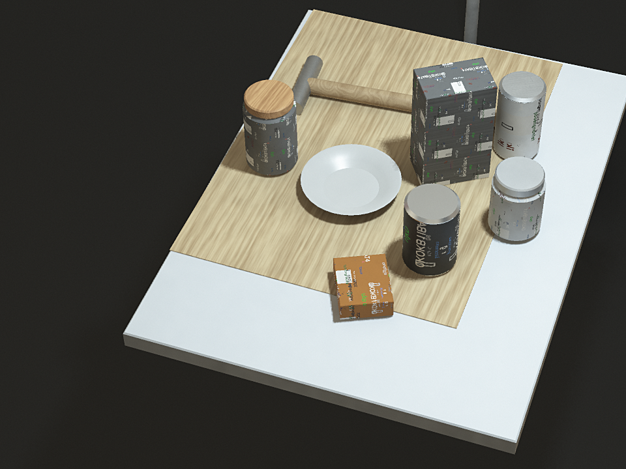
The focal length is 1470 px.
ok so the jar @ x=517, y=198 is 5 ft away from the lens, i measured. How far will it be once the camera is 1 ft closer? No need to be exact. 4 ft
